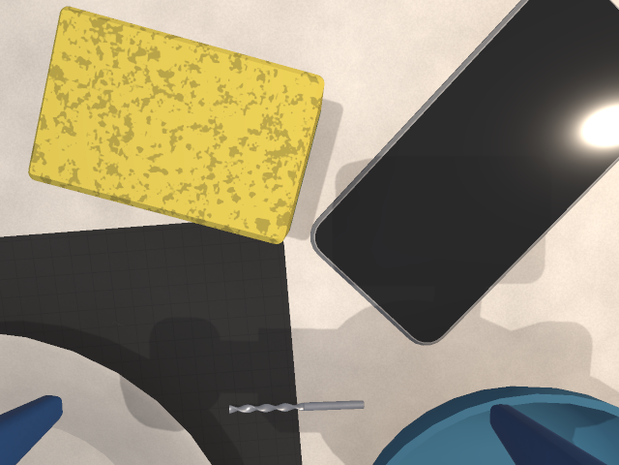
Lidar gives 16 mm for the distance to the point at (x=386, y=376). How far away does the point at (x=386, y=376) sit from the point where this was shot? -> That 16 mm doesn't fit this picture. I'd estimate 16.5 centimeters.
